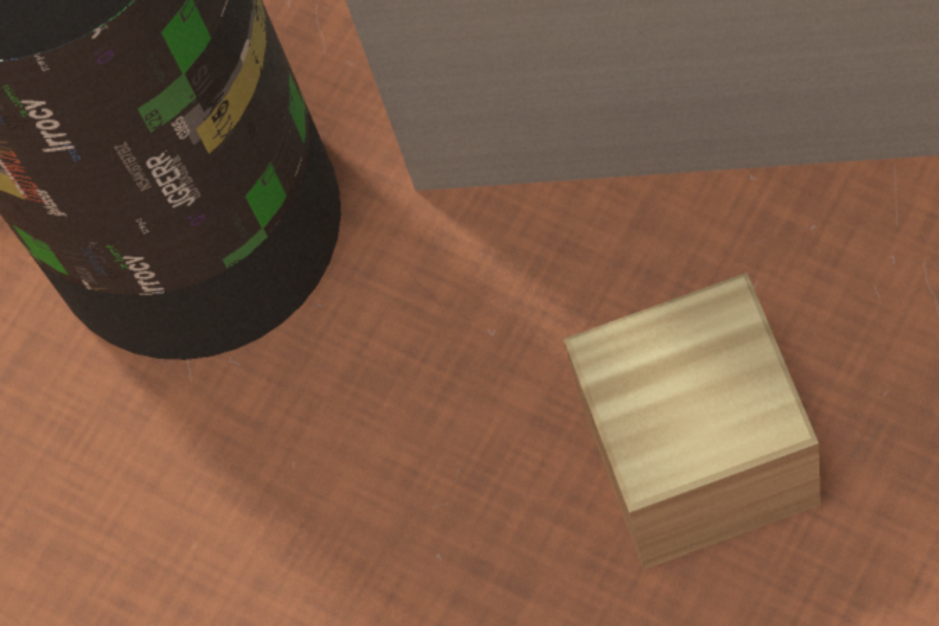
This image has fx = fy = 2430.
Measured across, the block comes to 0.045 metres.
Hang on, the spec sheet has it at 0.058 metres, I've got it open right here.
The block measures 0.058 metres across.
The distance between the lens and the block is 0.688 metres.
